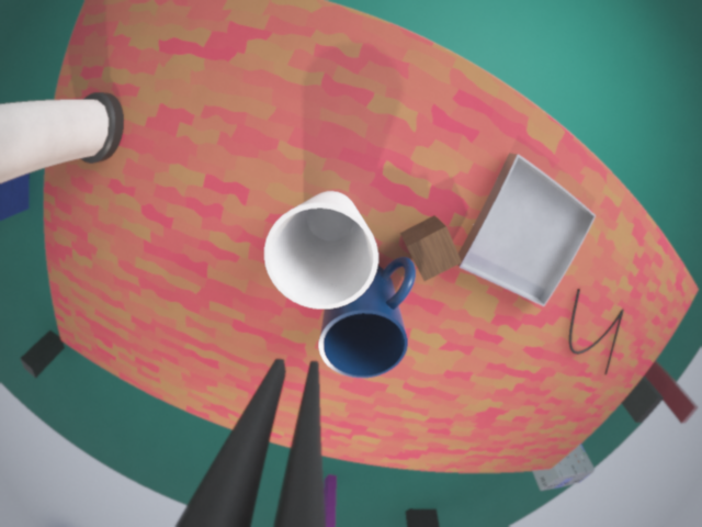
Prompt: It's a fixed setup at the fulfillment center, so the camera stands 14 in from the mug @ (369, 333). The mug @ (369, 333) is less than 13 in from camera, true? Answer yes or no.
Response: no

